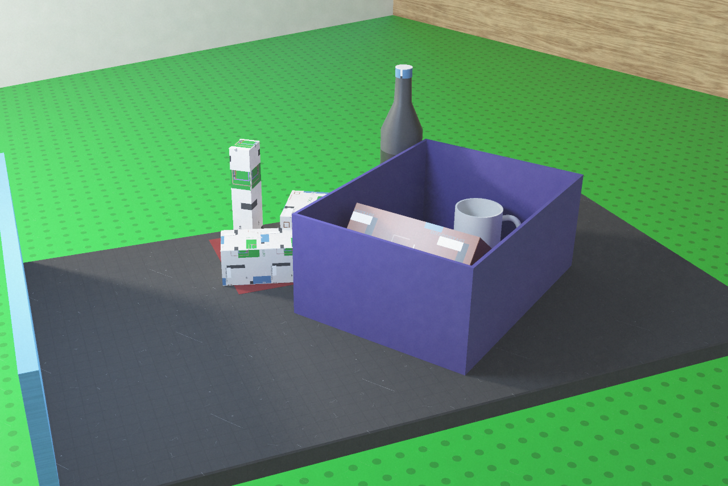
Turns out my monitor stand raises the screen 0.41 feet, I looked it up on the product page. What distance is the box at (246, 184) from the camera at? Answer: Approximately 4.9 feet.
